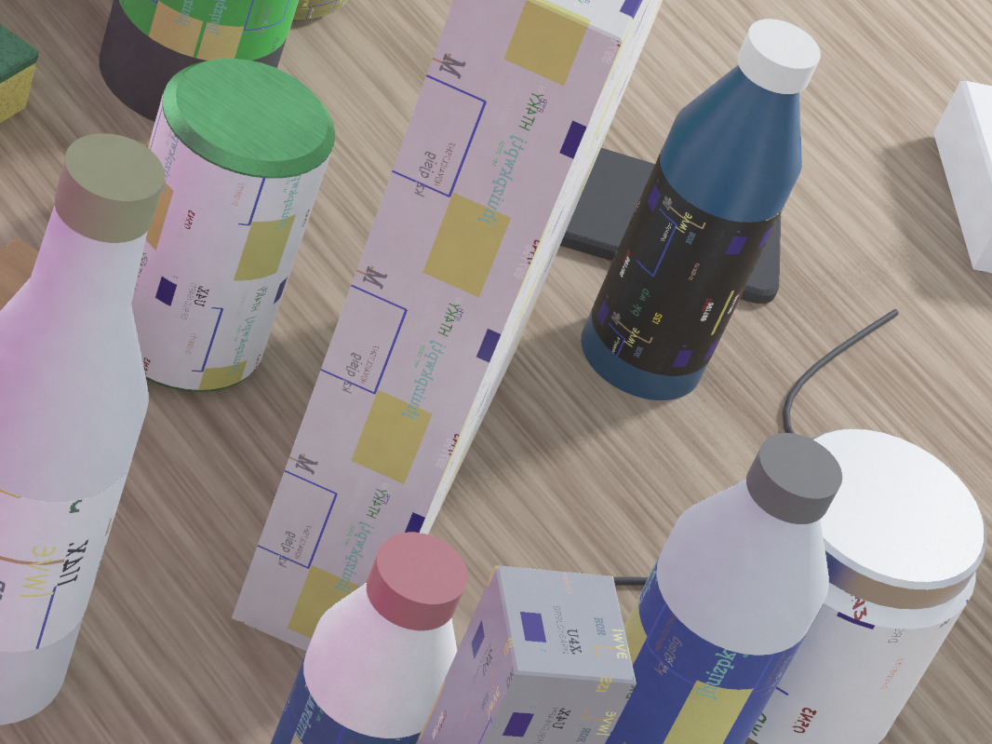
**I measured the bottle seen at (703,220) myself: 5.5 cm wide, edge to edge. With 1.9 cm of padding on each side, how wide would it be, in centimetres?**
9.3

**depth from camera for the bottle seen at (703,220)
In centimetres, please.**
117.1

